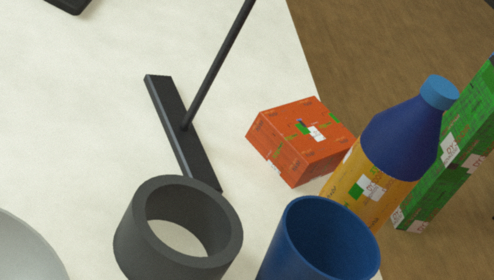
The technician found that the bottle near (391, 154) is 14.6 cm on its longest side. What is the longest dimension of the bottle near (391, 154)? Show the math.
Actual size = 14.6 cm (given)
No estimate is needed, so the answer is 14.6 cm.
